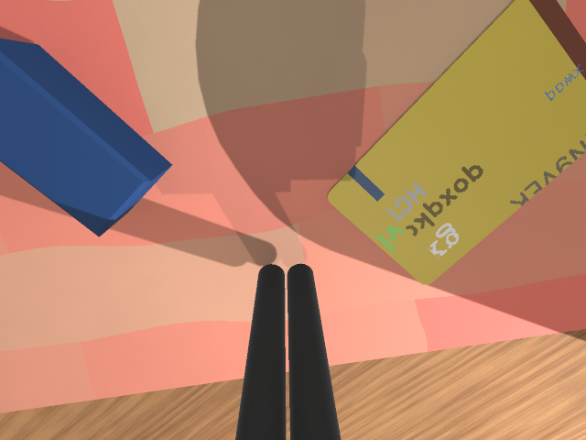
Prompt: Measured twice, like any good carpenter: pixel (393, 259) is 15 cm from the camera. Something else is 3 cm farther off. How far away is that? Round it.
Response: 18 cm

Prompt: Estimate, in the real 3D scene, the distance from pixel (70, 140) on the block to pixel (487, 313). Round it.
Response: 18 cm

